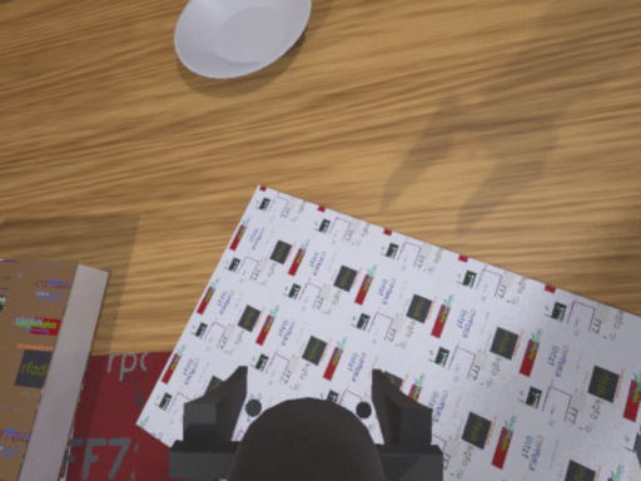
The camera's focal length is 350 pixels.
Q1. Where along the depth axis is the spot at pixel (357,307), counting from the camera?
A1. Estimated at 255 mm.

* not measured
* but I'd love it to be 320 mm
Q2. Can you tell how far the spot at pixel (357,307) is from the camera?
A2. I'd estimate 255 mm.

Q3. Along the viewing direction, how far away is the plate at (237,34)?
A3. 362 mm or so.

